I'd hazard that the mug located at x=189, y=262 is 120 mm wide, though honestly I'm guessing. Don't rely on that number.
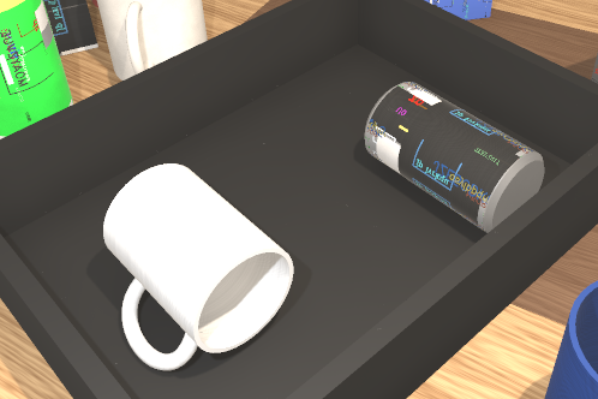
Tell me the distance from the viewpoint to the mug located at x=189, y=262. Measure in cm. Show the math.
Actual size ~ 11.7 cm
Opposite edges: (106, 214), (250, 337)
Size in pixels = sqrt((250 - 106)**2 + (337 - 214)**2) = 189 px
Focal length ~ 760 px
Distance from the camera = focal length * actual size / size in pixels = 760 * 11.7 / 189 = 47.0 cm
